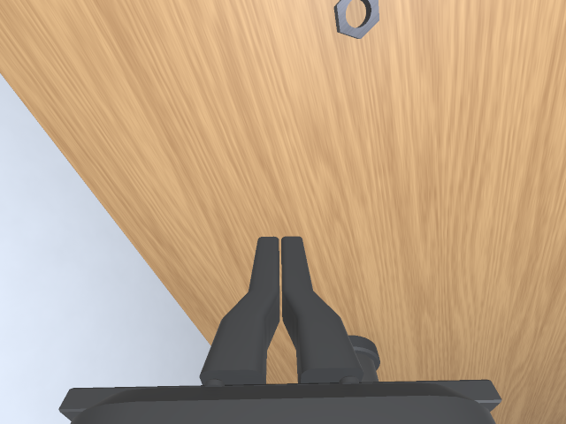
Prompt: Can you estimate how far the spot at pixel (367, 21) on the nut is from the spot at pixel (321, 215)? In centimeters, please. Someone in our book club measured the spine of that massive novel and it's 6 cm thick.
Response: The segment joining the spot at pixel (367, 21) on the nut and the spot at pixel (321, 215) has a length of 16 cm.

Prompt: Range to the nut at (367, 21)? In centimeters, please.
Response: The range from the camera to the nut at (367, 21) is 18 cm.

